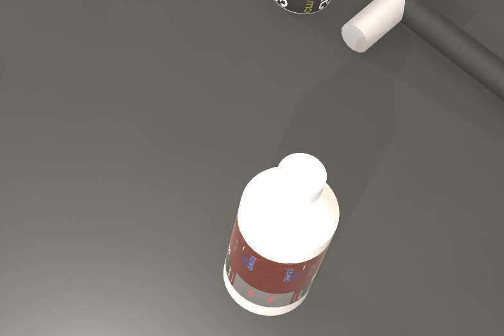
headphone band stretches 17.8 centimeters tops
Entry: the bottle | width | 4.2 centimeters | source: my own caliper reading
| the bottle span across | 4.2 centimeters |
